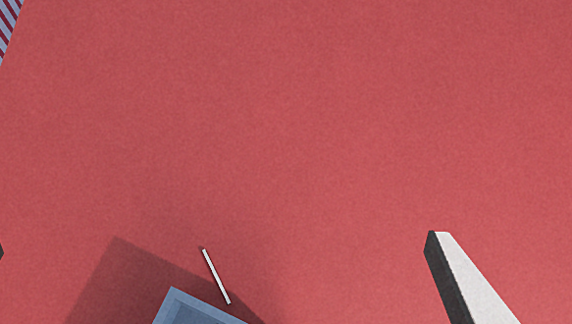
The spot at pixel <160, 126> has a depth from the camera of 368 millimeters.
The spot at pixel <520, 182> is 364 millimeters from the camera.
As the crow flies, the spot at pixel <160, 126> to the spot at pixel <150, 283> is 108 millimeters.
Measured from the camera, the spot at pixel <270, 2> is 400 millimeters away.
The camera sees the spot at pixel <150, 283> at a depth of 313 millimeters.
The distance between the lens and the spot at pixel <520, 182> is 364 millimeters.
